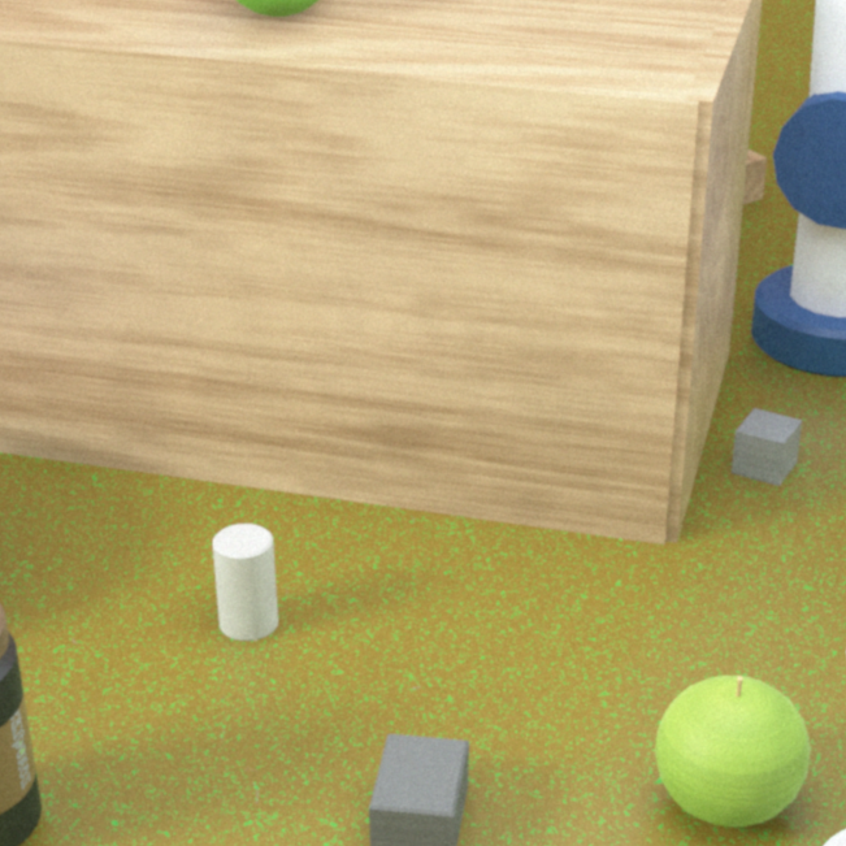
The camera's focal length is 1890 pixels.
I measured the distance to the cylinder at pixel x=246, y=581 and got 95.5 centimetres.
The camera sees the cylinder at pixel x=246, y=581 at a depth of 95.5 centimetres.
